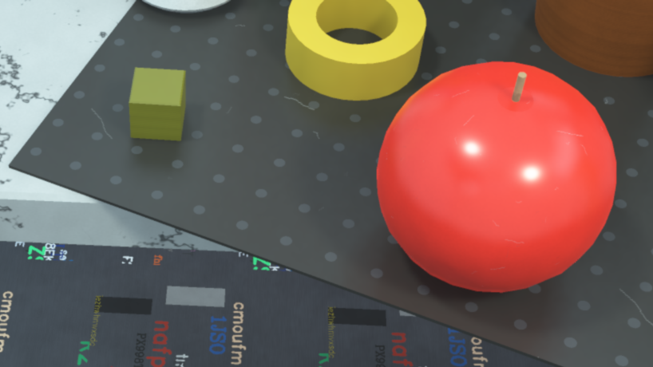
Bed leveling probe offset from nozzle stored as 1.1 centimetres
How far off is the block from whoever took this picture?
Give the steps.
Real span ≈ 2.1 cm
Edge pixels: (129, 102), (185, 105)
Apparent span = √((185 − 129)² + (105 − 102)²) = 56 px
Focal length ≈ 1260 px
Distance = focal length × real span ÷ apparent span = 1260 × 2.1 ÷ 56 = 47.2 cm
